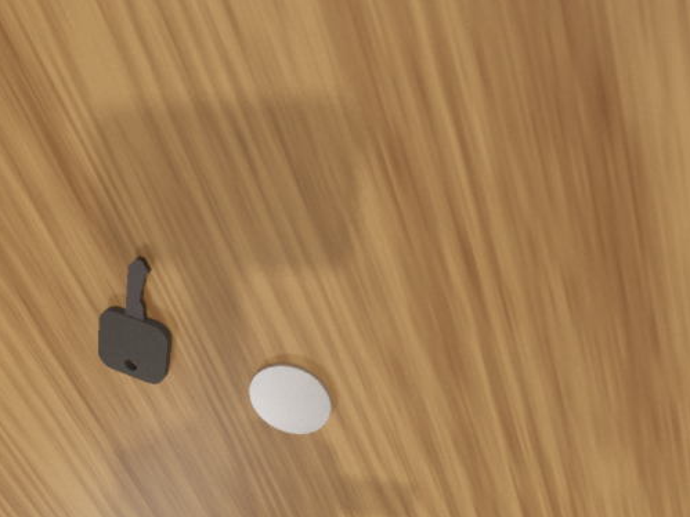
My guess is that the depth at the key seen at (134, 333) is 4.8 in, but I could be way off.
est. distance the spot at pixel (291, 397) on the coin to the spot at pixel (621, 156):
3.9 in
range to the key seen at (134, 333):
6.6 in
